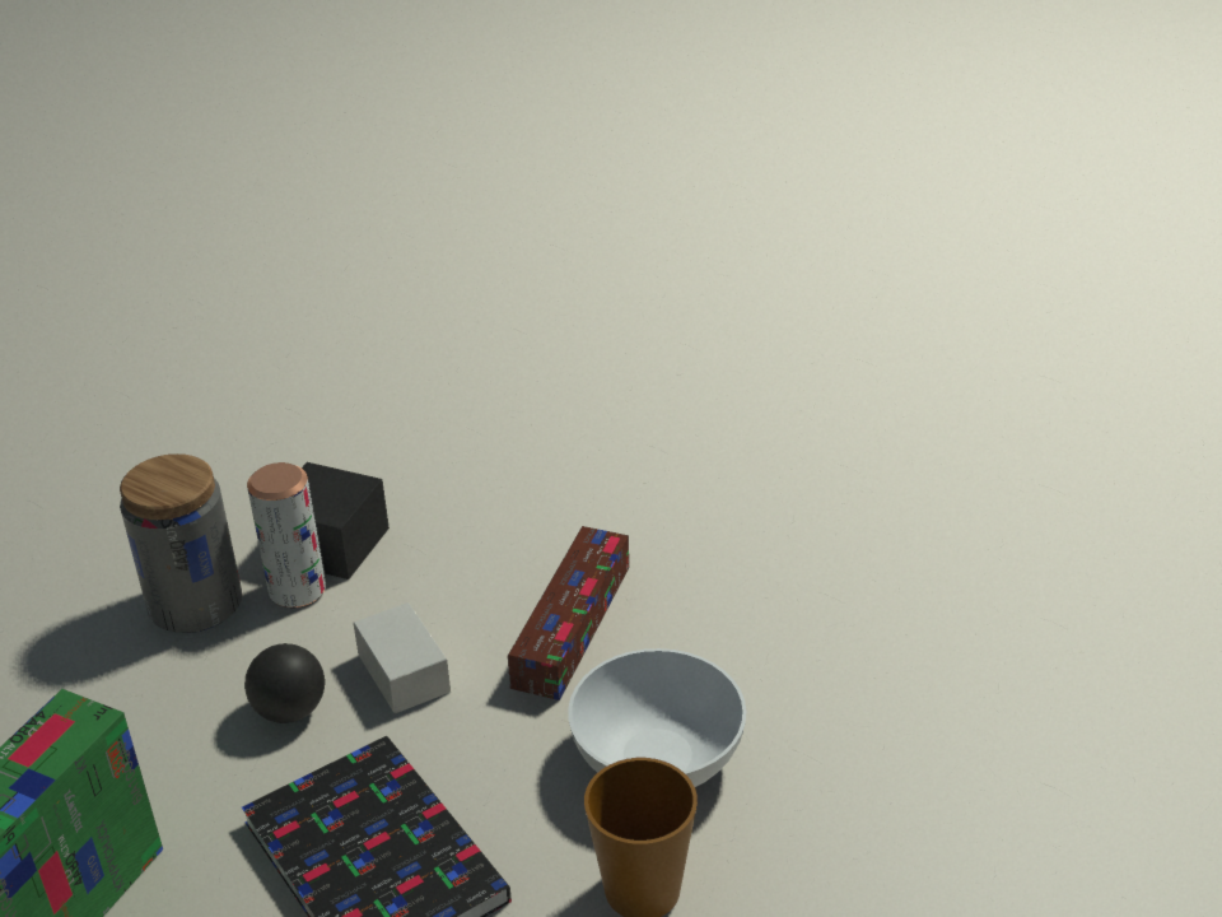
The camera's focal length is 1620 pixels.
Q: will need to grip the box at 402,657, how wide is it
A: Roughly 0.06 metres.
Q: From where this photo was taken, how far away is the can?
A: Roughly 1.44 metres.
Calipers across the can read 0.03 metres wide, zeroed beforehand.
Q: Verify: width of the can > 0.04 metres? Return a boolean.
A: False
